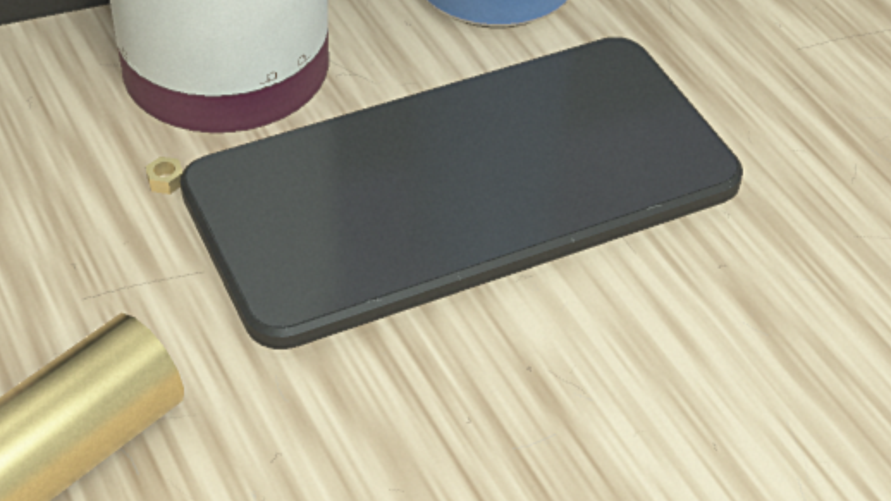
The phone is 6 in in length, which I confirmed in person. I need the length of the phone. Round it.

6 in

